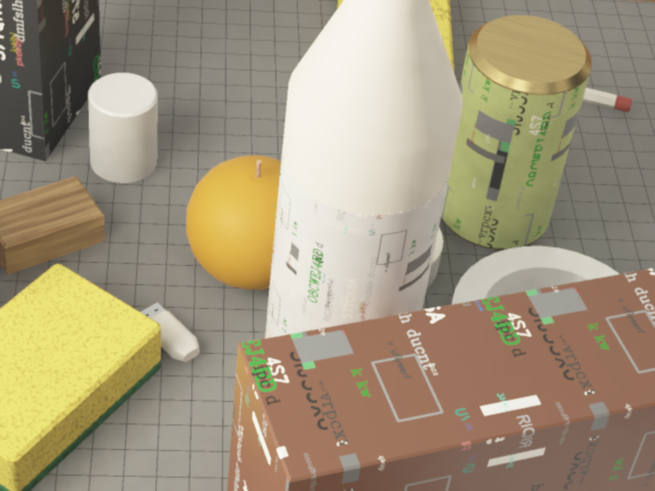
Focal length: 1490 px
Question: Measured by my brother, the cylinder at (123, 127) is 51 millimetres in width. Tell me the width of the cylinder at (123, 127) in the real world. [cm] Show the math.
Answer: Physical size ≈ 5.1 cm (from the question)
No estimate is needed, so the answer is 5.1 cm.
